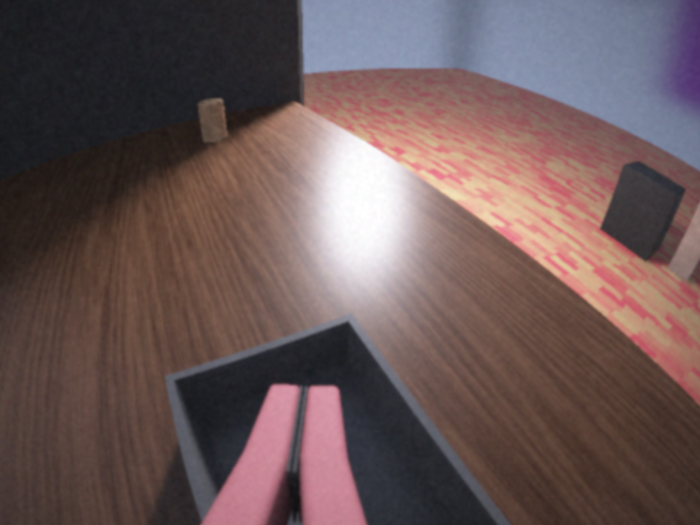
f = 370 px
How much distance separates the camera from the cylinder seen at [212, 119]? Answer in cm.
43.7 centimetres
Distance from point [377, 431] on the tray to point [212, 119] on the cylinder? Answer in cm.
43.1 centimetres
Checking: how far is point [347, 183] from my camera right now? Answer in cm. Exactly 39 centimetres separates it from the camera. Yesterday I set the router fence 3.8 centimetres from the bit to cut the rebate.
39 centimetres
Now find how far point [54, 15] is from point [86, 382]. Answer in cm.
60.2 centimetres
